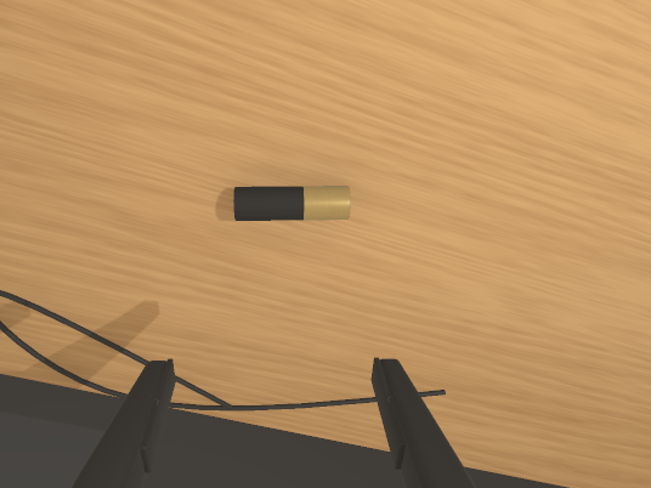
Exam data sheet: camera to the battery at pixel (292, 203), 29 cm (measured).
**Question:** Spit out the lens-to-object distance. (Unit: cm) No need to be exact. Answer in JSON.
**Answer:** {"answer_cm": 29}

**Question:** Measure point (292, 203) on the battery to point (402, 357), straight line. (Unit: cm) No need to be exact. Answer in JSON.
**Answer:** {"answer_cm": 19}

